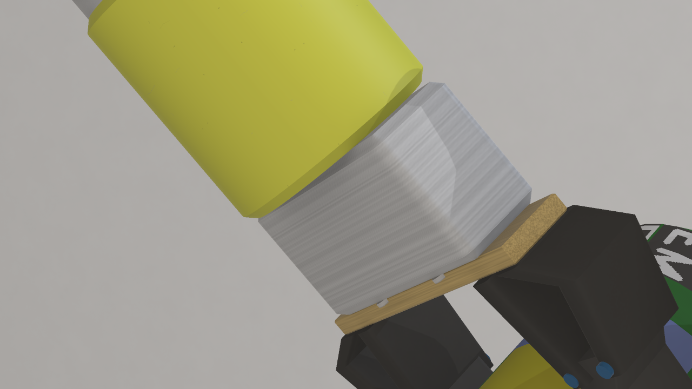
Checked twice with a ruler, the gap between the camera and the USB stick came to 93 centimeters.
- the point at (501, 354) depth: 320 centimeters
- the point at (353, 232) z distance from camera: 44 centimeters
